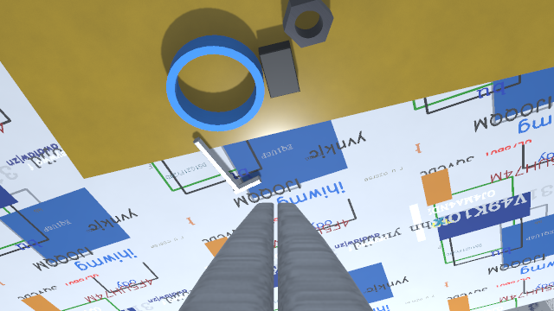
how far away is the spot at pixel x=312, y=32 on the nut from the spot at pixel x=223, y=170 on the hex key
About 0.186 m

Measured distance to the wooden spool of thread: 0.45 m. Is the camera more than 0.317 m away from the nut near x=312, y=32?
Yes

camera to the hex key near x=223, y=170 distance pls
About 0.486 m

